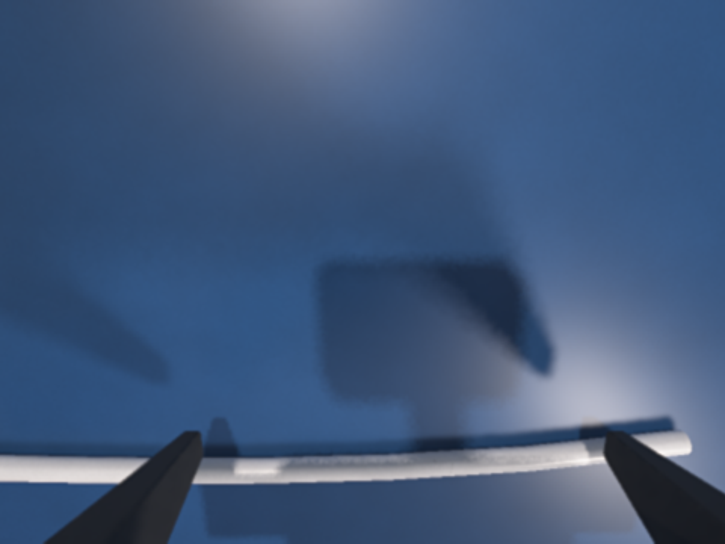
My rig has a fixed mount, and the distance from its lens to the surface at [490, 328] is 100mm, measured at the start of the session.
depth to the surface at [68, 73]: 84mm
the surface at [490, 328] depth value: 100mm
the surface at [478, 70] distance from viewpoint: 84mm
